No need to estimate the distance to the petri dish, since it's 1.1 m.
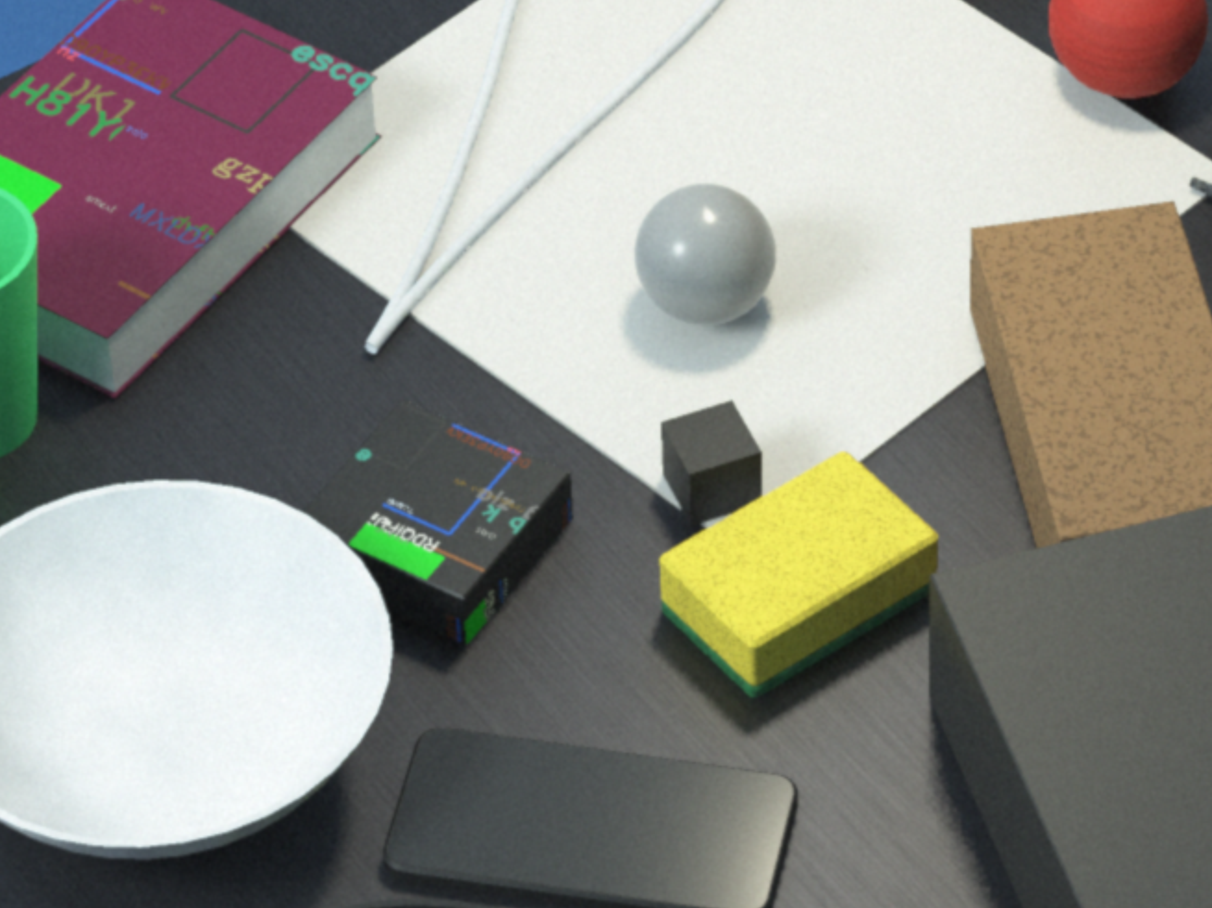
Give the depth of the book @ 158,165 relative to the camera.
2.39 m
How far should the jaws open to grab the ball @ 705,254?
0.06 m
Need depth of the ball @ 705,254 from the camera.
2.34 m
